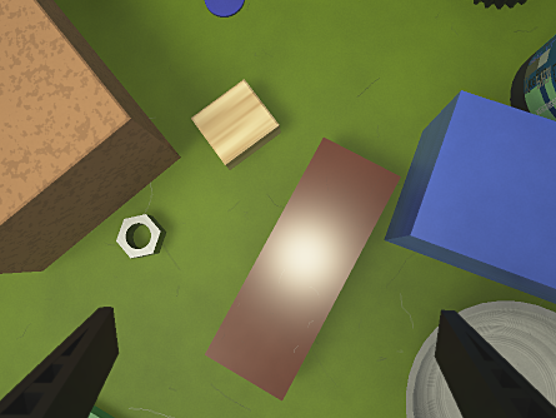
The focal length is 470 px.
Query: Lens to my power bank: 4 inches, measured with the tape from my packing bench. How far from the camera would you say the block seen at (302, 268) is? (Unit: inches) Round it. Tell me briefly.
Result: Roughly 8 inches.
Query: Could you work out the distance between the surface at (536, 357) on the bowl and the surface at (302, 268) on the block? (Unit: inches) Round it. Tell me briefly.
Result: That's roughly 5 inches.
